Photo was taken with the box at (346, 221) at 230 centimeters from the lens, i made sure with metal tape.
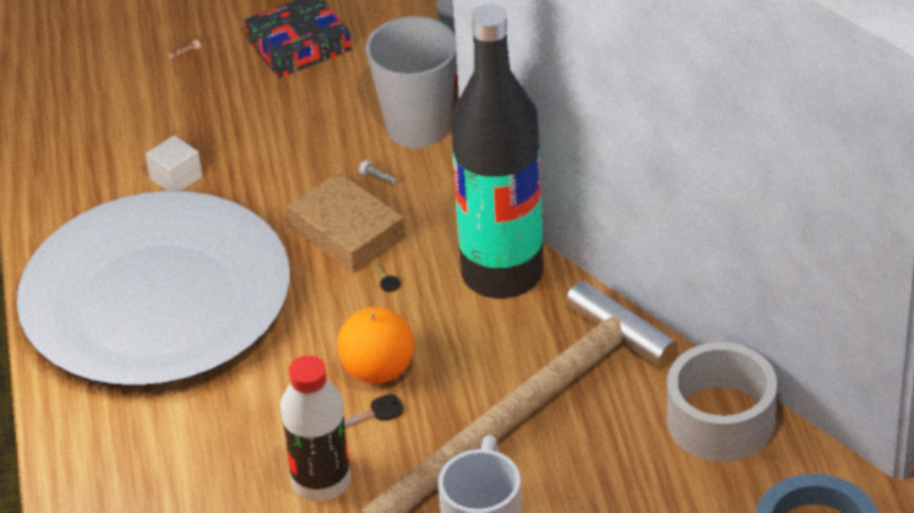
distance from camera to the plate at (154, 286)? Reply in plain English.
The camera is 227 centimeters from the plate at (154, 286).
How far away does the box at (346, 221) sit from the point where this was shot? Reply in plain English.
230 centimeters from the camera.
